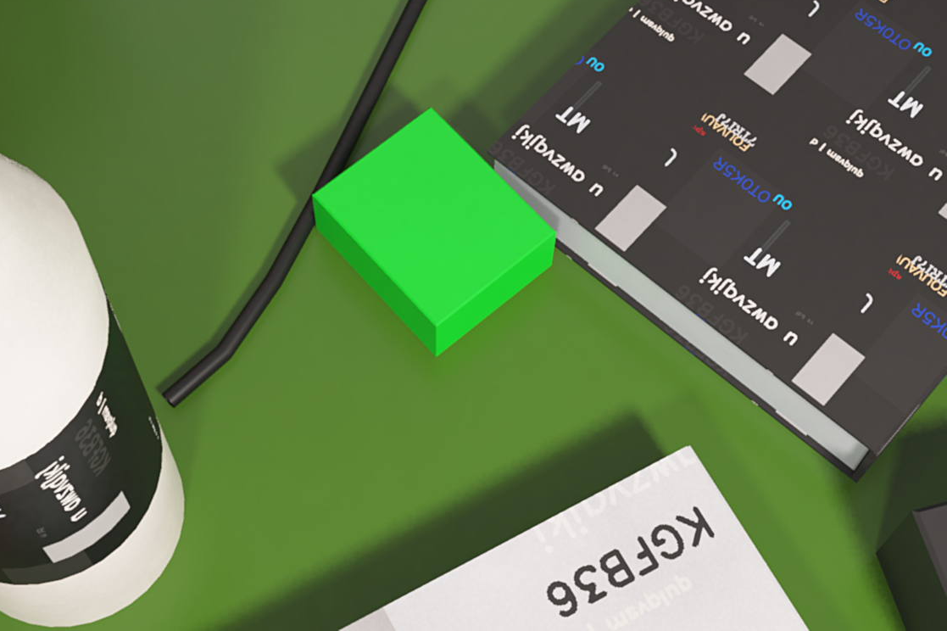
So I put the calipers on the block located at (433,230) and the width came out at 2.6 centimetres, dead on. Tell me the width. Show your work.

Actual size ≈ 2.6 cm, as given
No estimate is needed, so the answer is 2.6 cm.
